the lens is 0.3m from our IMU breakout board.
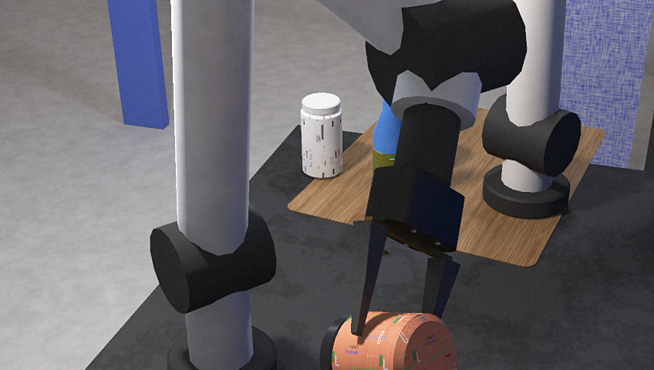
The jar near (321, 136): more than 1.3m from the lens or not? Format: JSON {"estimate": true}
